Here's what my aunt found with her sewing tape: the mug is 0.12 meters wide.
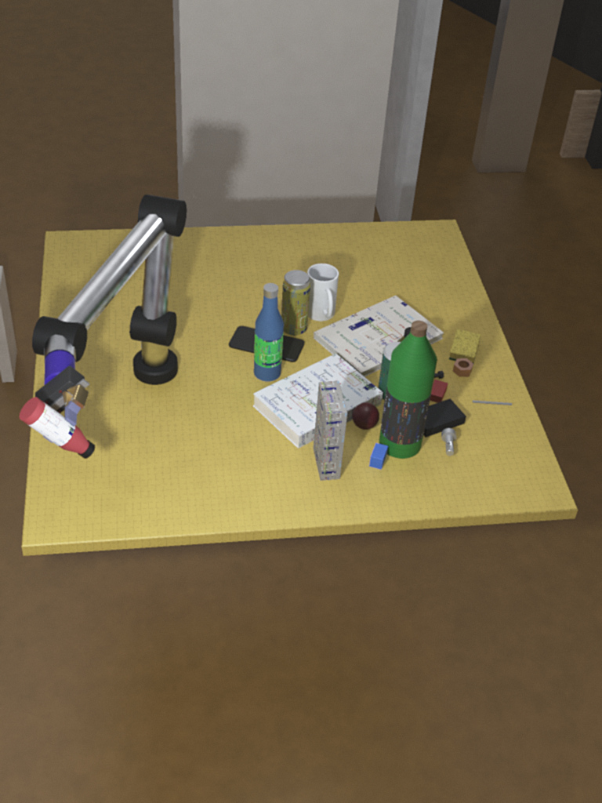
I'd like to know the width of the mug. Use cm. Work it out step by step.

Actual size = 12.0 cm (from the question)
There's nothing to calculate: the width is 12.0 cm.
